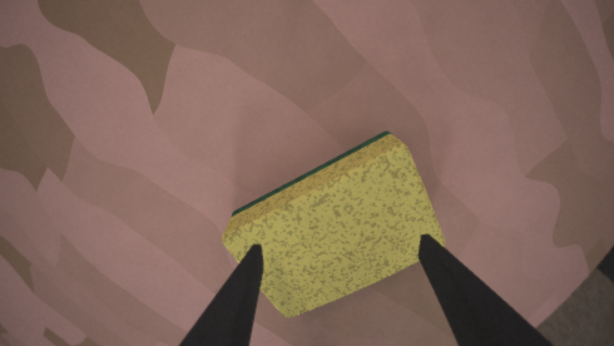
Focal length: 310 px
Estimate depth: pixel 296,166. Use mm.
The camera is 152 mm from pixel 296,166.
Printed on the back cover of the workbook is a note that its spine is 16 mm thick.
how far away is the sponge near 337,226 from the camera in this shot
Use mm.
Around 131 mm.
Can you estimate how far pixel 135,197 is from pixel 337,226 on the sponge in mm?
The distance is about 114 mm.
